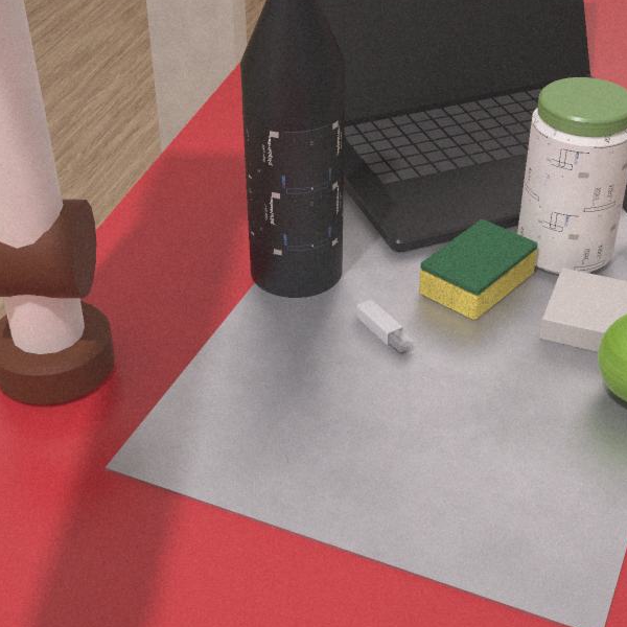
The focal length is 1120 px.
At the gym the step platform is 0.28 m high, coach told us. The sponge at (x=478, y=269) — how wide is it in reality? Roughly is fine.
0.06 m.
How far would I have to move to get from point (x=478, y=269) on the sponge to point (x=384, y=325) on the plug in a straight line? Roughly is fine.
0.09 m.
